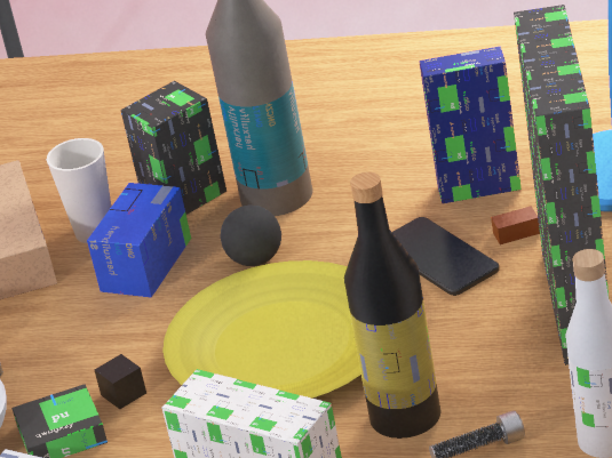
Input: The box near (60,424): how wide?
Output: 0.3 feet
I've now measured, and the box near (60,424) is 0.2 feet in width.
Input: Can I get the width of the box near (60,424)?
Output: 0.2 feet
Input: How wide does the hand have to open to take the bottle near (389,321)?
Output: 0.2 feet
